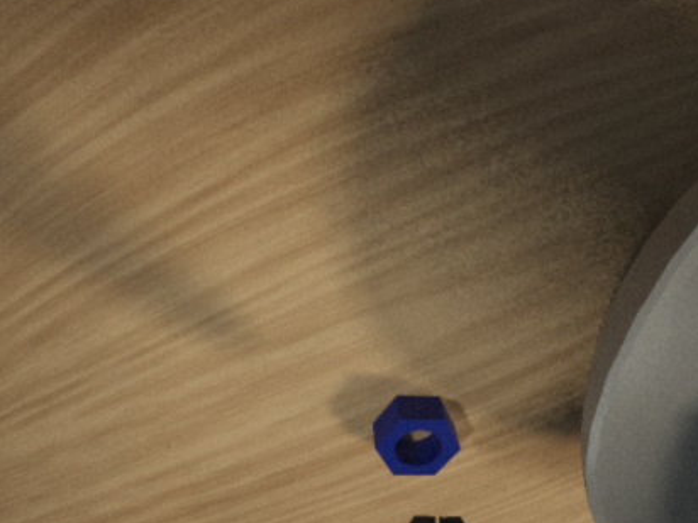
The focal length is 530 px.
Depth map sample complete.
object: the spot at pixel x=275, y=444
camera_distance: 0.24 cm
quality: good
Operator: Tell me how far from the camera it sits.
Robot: Roughly 18.5 cm. The 0.24 cm figure must have the wrong number or unit.
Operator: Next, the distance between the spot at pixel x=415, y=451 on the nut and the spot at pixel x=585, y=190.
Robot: 10.6 cm
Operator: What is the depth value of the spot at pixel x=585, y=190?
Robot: 14.9 cm
